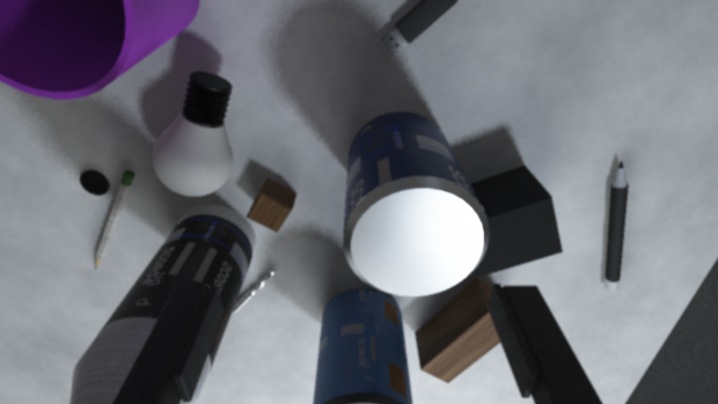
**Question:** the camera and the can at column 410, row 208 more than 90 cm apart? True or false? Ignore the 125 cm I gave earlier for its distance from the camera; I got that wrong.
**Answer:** False

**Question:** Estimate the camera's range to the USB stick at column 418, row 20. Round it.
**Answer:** Approximately 24 cm.

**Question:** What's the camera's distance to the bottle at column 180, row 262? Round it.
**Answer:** 25 cm or so.

